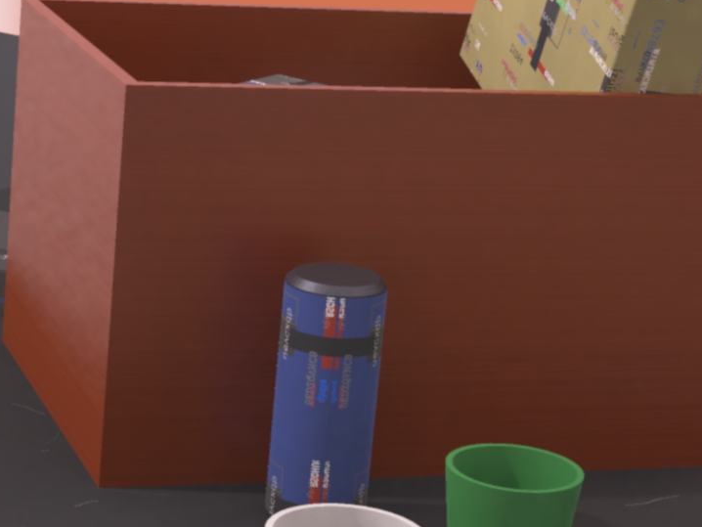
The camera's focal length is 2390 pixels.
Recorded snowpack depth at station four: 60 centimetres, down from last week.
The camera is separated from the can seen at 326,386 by 122 centimetres.
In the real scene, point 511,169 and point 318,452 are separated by 20 centimetres, point to point.
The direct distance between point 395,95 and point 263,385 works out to 17 centimetres.
